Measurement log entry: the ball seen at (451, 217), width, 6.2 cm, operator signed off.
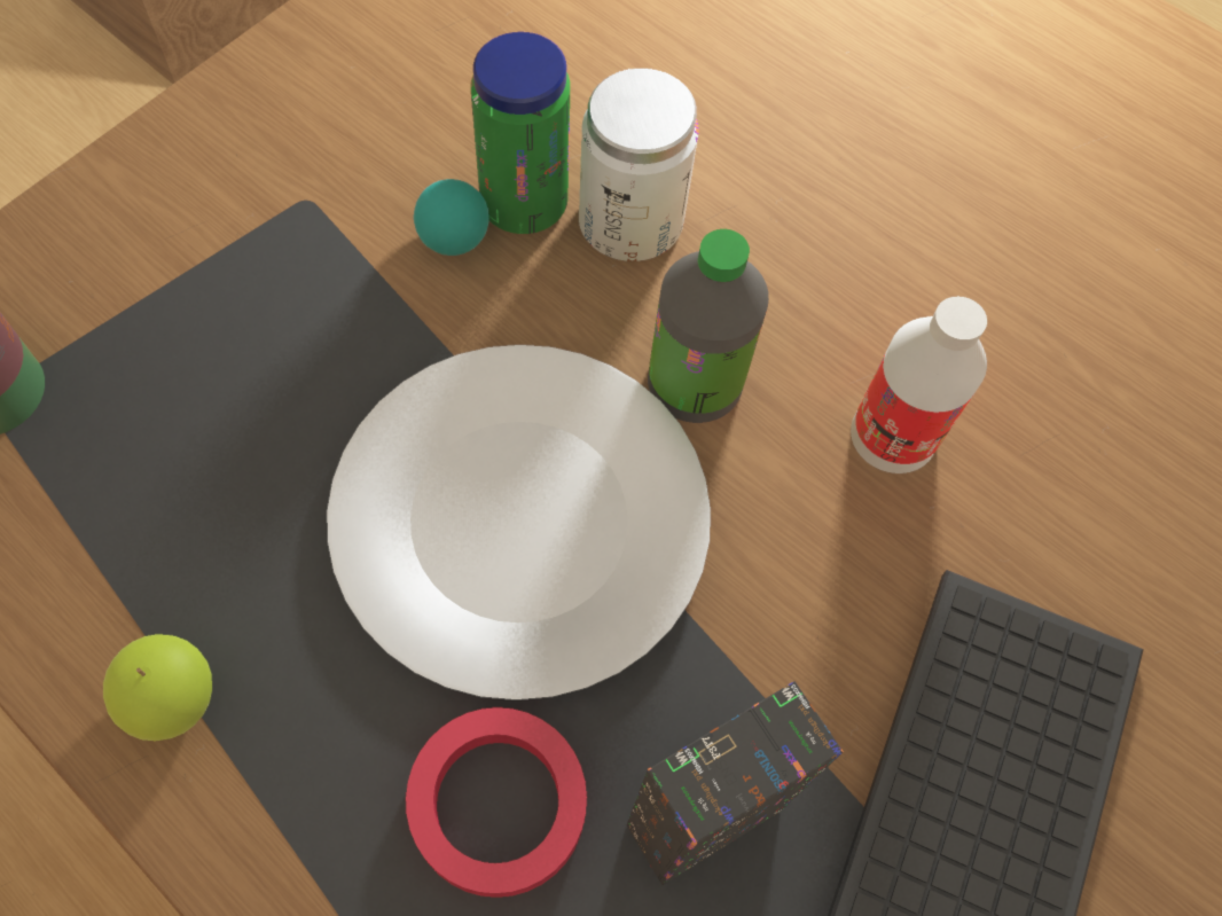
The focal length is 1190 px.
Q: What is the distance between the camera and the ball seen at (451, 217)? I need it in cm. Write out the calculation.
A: Actual size ≈ 6.2 cm (as stated)
Endpoints: (414, 217), (487, 217)
Apparent size = 487 - 414 = 73 px
Distance from the camera = focal length × actual size / apparent size = 1190 × 6.2 / 73 = 101.1 cm
